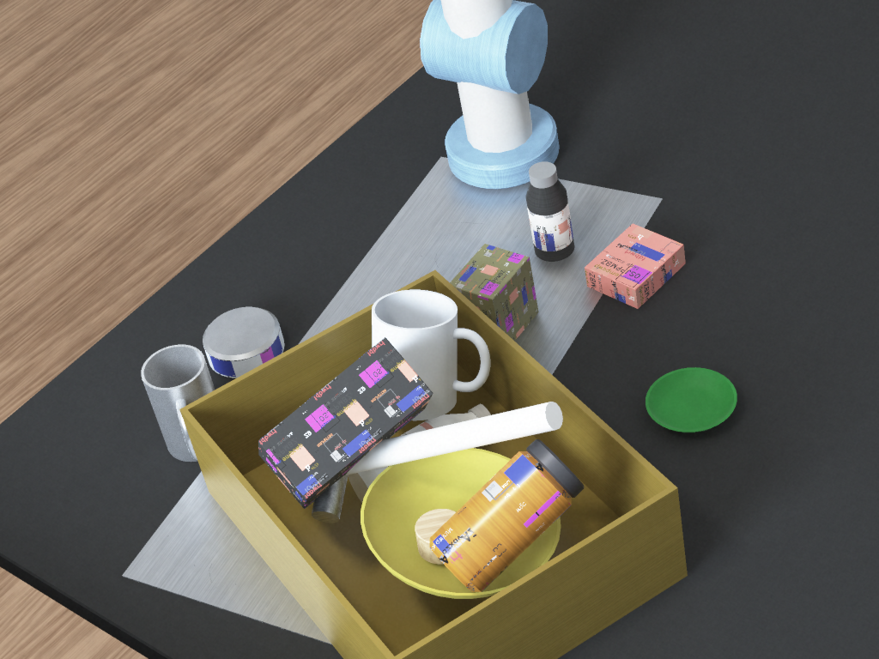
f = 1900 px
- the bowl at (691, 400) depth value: 1.91 meters
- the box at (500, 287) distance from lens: 1.96 meters
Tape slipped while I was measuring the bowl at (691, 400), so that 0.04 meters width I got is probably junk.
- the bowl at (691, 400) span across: 0.09 meters
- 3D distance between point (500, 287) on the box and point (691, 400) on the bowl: 0.23 meters
